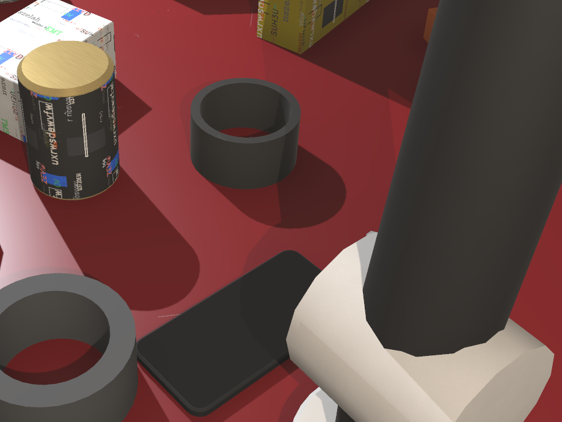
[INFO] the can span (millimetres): 126
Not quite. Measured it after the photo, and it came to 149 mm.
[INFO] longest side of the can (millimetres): 149
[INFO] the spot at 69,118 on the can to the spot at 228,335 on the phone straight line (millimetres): 237
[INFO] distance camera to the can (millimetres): 851
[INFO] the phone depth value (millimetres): 777
